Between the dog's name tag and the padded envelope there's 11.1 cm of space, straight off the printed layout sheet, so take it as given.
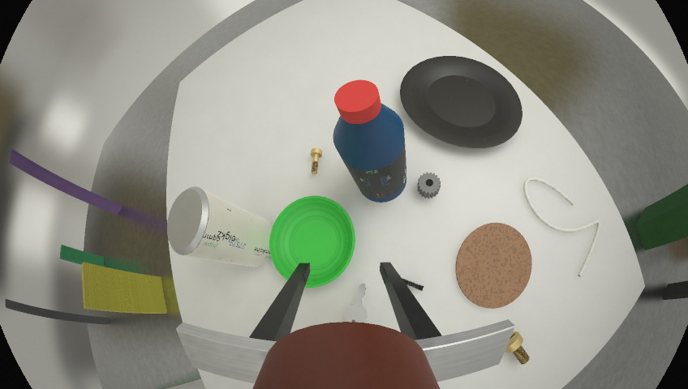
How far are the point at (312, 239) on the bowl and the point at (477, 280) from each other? ~18.8 cm
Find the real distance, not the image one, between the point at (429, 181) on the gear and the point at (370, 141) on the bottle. About 11.3 cm apart.
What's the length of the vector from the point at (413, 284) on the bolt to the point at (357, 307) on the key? Somewhere around 6.3 cm.
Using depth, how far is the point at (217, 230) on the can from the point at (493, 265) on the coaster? Approximately 27.1 cm.
